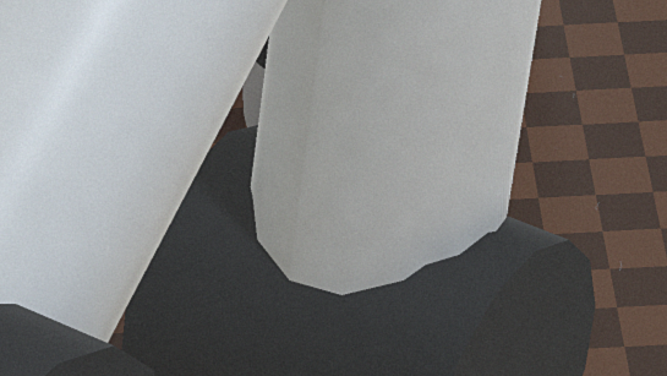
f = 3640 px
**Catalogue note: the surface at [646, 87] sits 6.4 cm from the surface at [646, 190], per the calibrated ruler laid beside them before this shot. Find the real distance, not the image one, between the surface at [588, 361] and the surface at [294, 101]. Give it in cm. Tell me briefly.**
I get 25.3 cm.

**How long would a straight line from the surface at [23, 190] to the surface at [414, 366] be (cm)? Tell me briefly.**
I get 26.2 cm.

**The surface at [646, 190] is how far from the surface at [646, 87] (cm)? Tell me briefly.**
According to the information above, 6.4 cm.

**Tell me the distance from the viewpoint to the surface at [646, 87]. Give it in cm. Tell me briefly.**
The camera is 142.6 cm from the surface at [646, 87].

